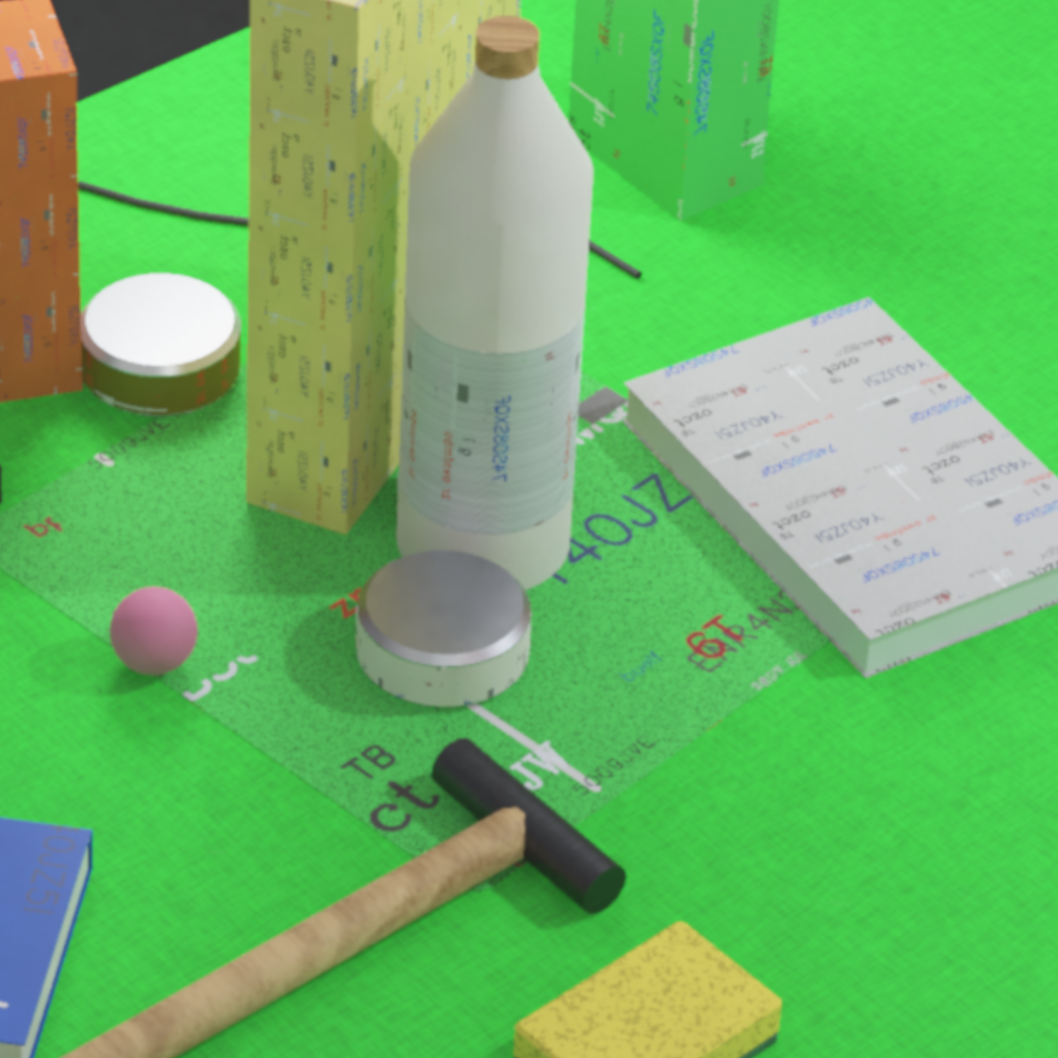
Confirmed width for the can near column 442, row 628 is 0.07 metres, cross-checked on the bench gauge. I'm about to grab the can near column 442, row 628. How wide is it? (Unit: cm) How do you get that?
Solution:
Actual size = 7.0 cm (given)
There's nothing to calculate: the width is 7.0 cm.
